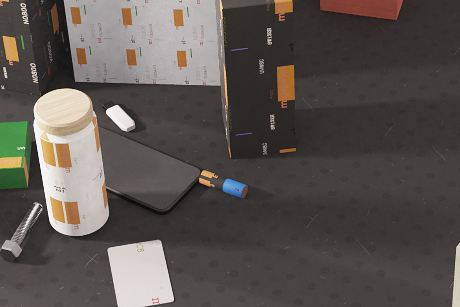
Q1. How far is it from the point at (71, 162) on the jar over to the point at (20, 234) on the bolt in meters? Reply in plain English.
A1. Around 0.11 m, point to point.

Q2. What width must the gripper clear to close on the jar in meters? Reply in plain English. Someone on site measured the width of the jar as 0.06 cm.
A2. That 0.06 cm doesn't fit this picture. I'd estimate 0.06 m.

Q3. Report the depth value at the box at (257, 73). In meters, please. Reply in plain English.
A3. Depth: 1.6 m.

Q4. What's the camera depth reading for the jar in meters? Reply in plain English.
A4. 1.53 m from the camera.

